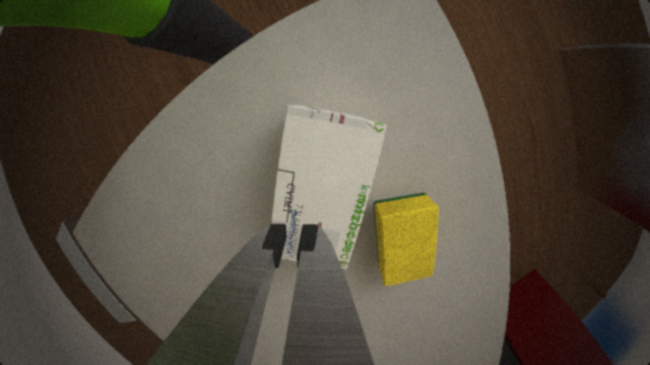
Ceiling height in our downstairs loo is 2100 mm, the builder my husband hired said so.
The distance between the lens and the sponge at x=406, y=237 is 199 mm.
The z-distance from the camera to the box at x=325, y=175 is 161 mm.
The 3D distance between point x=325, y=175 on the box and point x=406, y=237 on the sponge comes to 100 mm.
